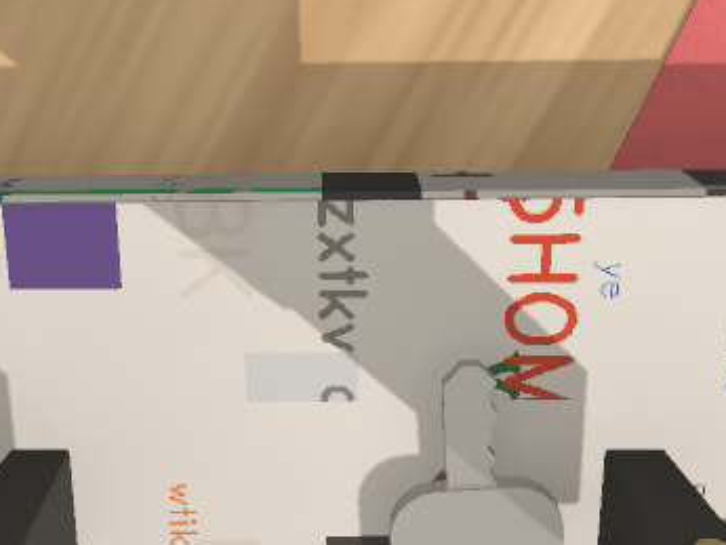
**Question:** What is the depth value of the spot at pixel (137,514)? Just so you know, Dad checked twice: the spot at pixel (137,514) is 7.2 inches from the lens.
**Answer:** 7.2 inches

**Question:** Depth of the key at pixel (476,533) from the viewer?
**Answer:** 7.2 inches

